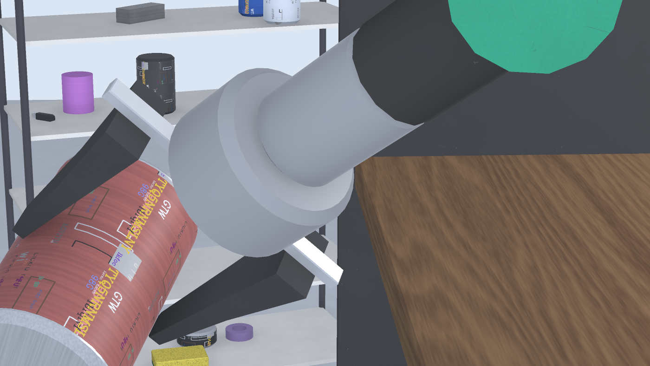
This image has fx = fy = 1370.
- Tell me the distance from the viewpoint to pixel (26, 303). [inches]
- 22.6 inches
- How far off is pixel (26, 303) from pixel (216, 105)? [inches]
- 5.1 inches
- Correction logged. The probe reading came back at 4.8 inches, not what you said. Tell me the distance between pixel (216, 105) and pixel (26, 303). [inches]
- 4.8 inches
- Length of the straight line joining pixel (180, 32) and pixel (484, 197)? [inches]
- 57 inches
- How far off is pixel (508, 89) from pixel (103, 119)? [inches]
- 55.3 inches
